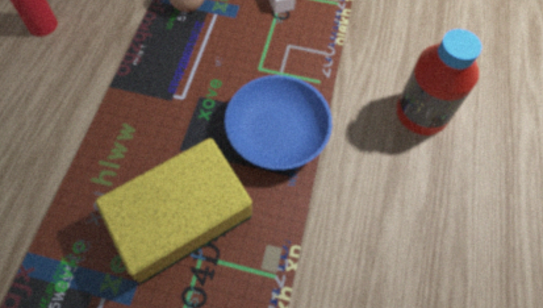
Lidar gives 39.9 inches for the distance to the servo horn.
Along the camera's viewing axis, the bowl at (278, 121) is 18.2 inches out.
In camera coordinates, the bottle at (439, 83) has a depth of 15.6 inches.
